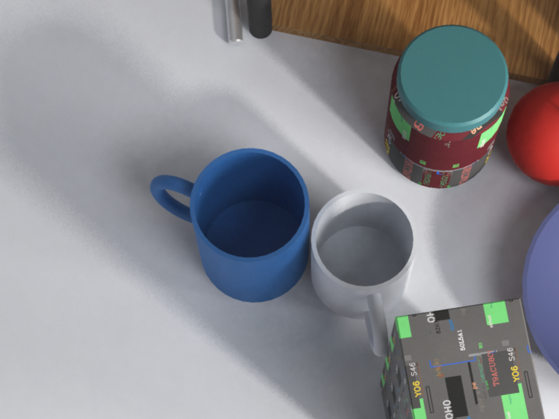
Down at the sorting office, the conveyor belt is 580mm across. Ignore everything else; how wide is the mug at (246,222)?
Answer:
84mm
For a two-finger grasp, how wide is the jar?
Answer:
76mm
